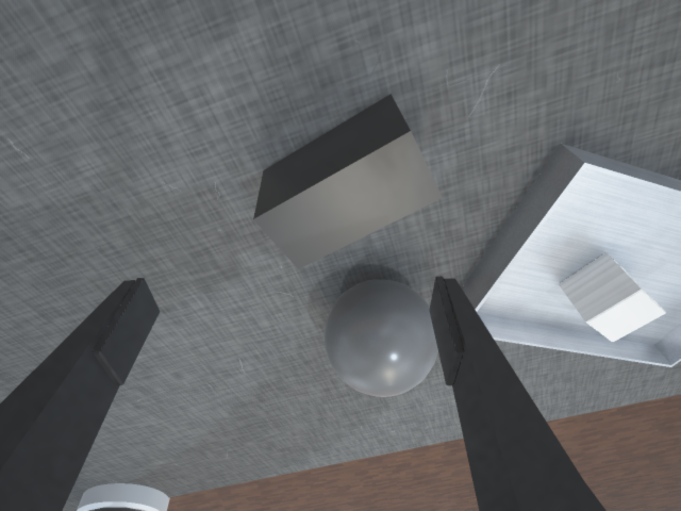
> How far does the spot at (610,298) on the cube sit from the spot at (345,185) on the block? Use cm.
17.4 centimetres.
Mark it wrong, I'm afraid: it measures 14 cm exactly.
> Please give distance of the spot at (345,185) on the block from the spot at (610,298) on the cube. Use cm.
14 centimetres.
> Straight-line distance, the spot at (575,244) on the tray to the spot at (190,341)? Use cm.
20.4 centimetres.
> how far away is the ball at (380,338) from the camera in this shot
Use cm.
15.1 centimetres.
